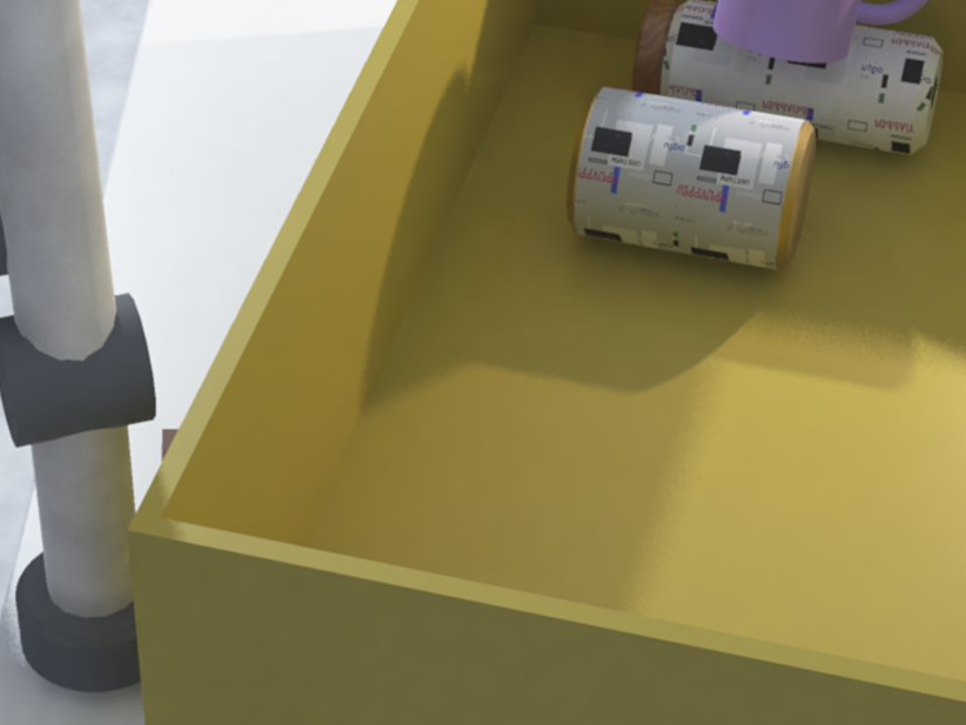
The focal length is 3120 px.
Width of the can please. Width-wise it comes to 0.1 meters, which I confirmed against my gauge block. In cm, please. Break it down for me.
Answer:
Real size: about 10.0 cm (given)
Answer: 10.0 cm
